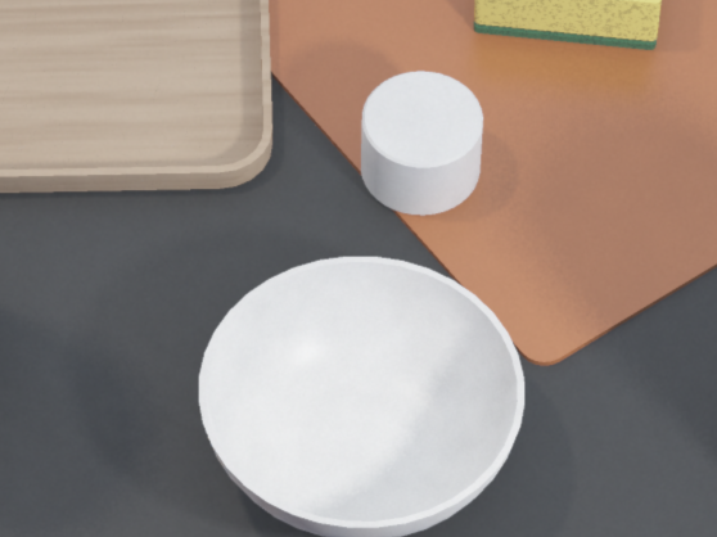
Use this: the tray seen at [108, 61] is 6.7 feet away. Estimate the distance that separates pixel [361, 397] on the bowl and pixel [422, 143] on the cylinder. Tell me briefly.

It comes to 0.4 feet.

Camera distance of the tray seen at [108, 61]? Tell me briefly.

Depth: 6.7 feet.

